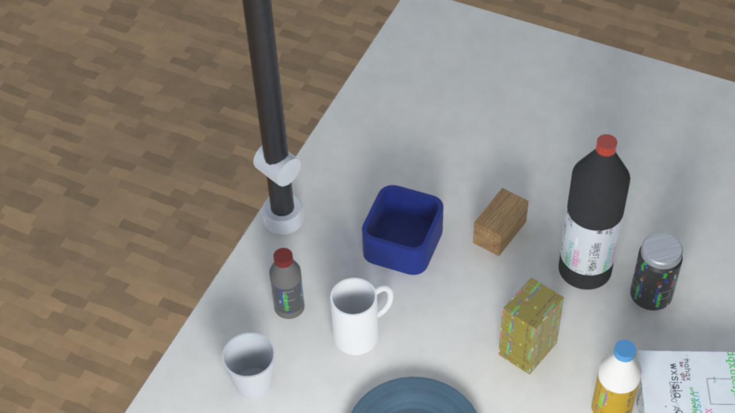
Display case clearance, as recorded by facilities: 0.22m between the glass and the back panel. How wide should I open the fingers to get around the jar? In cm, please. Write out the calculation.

Distance: about 201.6 cm
Edges: (635, 266), (678, 276)
Span in pixels = sqrt((678 - 635)^2 + (276 - 266)^2) = 44 px
Focal length: about 1290 px
Actual span = distance * span in pixels / focal length = 201.6 * 44 / 1290 = 6.9 cm
